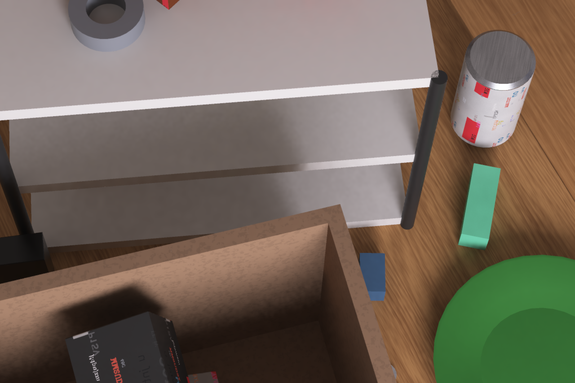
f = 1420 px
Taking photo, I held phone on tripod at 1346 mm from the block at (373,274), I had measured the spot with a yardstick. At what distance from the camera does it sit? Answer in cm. The z-distance from the camera to the block at (373,274) is 134.6 centimeters.
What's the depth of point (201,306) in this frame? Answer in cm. Along the camera's viewing axis, point (201,306) is 123.5 centimeters out.
